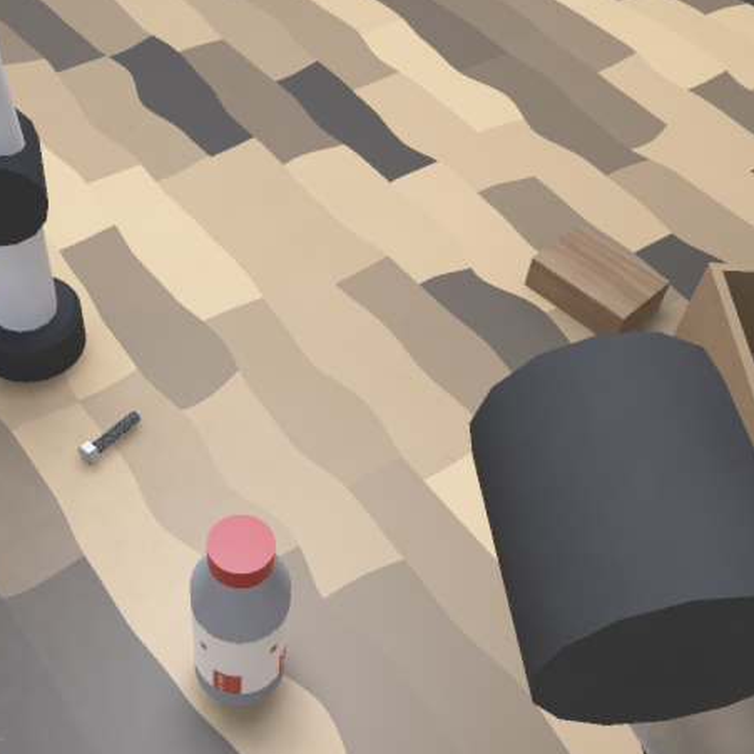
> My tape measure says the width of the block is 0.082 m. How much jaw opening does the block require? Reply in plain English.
The width of the block is 0.082 m.
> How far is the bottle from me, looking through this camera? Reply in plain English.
The camera sees the bottle at a depth of 0.469 m.
